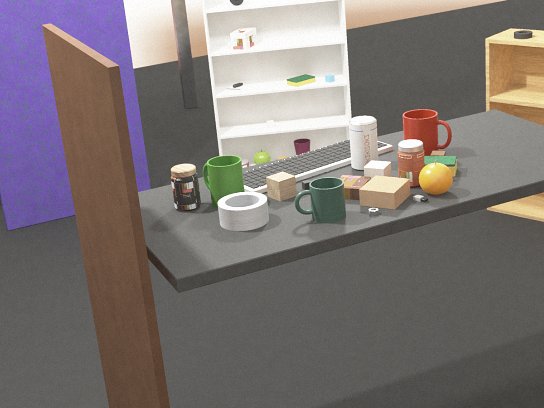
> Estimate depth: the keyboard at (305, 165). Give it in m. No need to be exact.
2.4 metres
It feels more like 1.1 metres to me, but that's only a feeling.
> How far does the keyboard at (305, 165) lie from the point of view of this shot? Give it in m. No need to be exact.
2.4 metres
